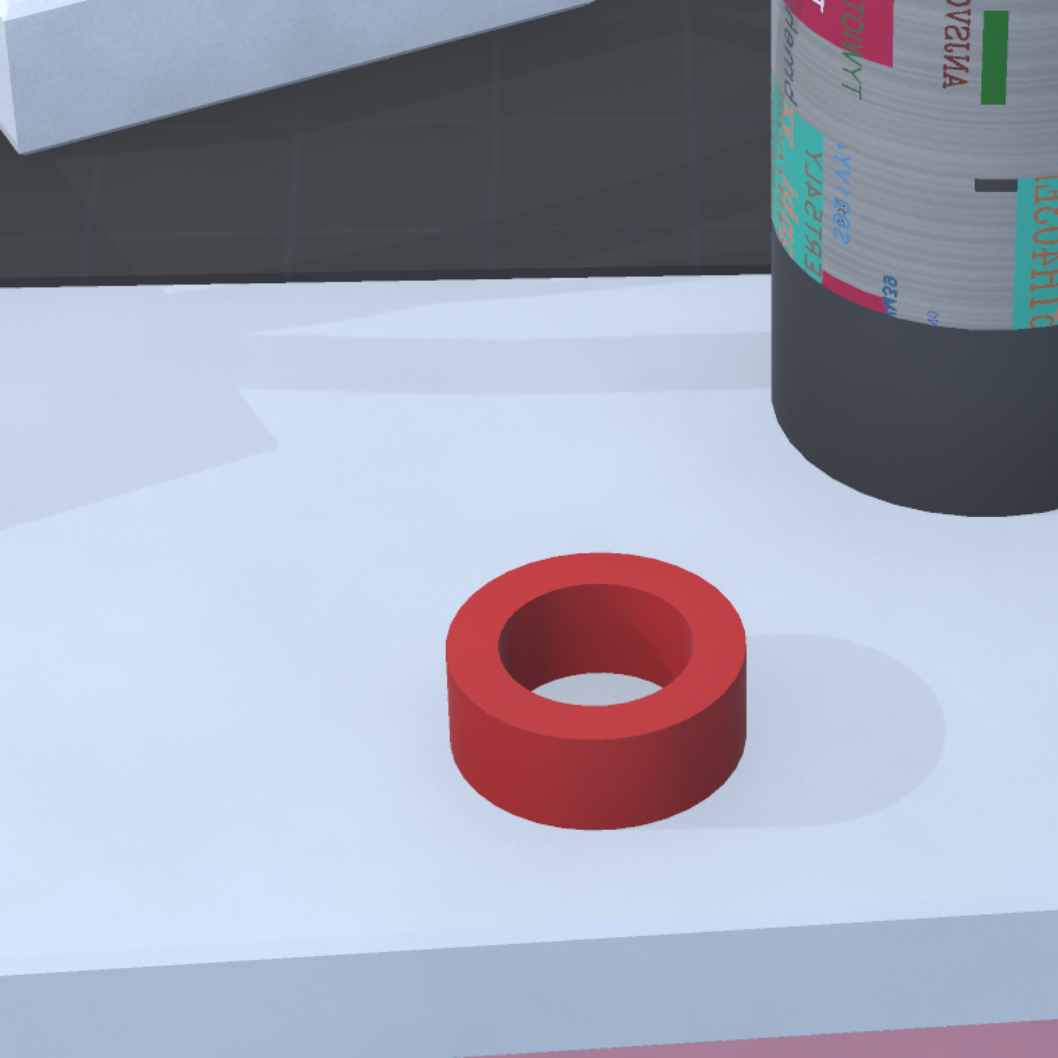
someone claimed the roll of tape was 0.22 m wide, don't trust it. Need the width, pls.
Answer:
Roughly 0.048 m
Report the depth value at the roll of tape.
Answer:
Roughly 0.773 m
